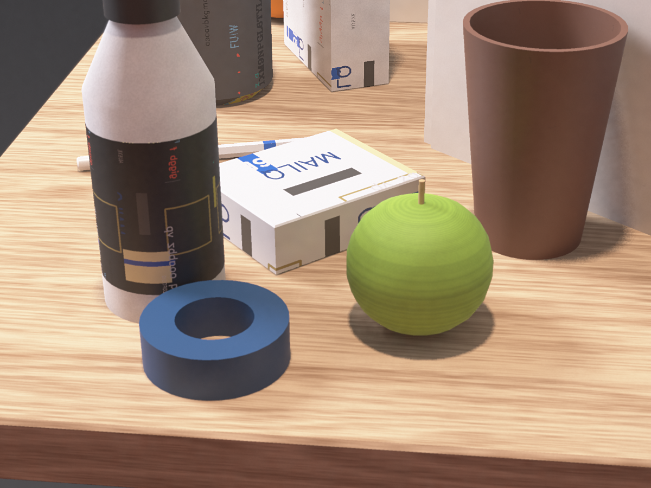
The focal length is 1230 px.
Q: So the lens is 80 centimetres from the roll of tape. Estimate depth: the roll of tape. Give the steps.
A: Distance ≈ 80.0 cm (your figure)
Answer: 80.0 cm
